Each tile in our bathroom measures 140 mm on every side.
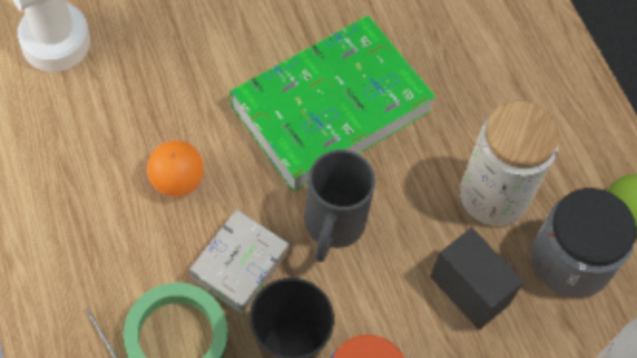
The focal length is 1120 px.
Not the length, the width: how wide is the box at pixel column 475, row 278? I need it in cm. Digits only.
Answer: 7.9
